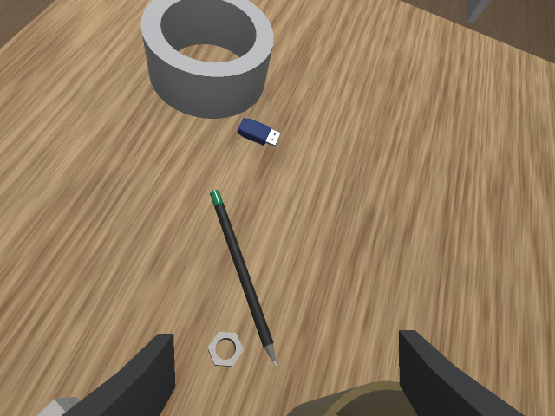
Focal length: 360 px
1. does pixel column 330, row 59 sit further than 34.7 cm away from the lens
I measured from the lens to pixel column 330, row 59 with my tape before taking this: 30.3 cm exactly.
No
